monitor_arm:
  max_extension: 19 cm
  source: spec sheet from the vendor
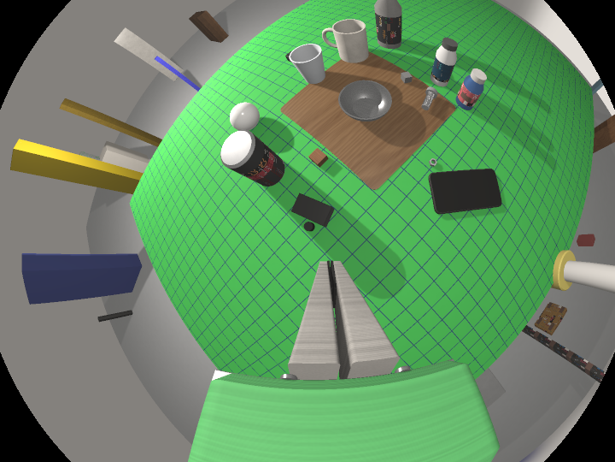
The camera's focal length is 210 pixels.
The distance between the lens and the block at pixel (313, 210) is 34 cm.
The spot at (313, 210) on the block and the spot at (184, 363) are 244 cm apart.
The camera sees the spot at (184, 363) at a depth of 166.9 cm.
